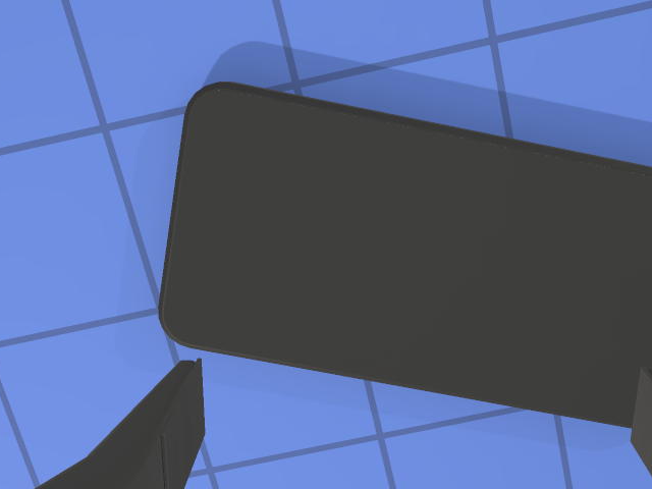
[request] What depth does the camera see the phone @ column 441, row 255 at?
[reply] 19.8cm
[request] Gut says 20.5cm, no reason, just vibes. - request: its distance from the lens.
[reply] 19.8cm
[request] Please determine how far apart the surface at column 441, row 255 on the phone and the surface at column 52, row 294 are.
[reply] 11.1cm
